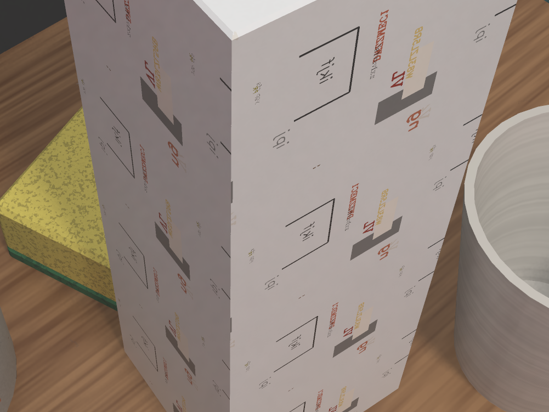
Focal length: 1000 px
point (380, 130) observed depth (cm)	21.8
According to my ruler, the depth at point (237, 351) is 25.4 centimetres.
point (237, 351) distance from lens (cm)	25.4
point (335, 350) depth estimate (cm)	29.7
